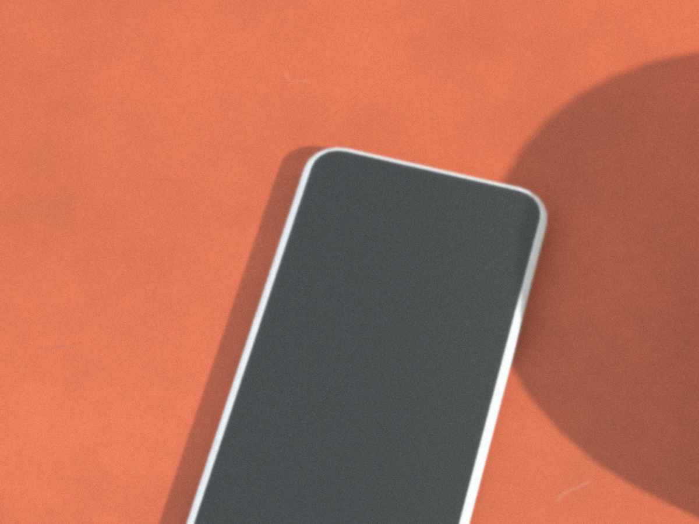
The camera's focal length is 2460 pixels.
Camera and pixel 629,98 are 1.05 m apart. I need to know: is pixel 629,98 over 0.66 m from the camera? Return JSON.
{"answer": true}

